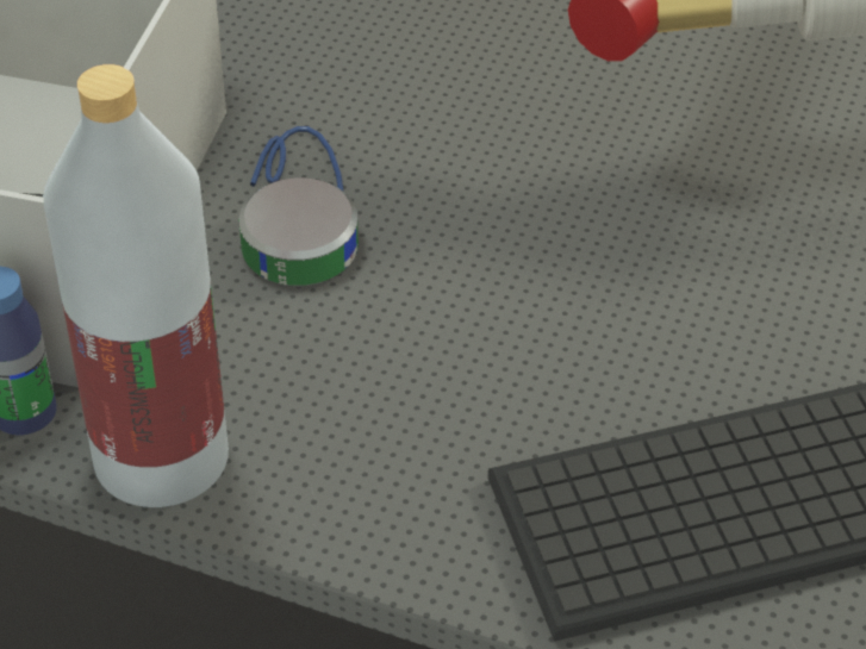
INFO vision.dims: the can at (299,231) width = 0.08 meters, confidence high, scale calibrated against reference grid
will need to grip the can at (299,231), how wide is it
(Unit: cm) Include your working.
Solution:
Real span = 8.0 cm (from the question)
No estimate is needed, so the answer is 8.0 cm.
